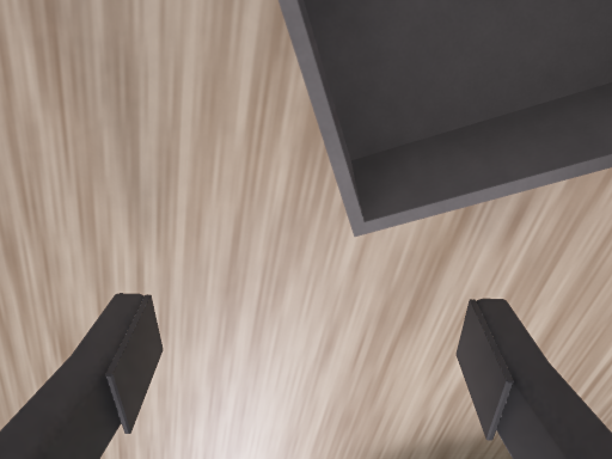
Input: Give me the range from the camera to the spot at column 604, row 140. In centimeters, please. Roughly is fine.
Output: 9
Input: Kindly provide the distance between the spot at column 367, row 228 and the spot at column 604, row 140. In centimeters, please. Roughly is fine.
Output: 5
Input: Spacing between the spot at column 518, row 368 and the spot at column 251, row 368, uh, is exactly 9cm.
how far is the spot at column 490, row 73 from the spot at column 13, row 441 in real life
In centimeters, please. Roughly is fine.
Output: 12
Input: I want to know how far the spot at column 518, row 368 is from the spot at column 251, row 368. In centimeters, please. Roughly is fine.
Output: 9
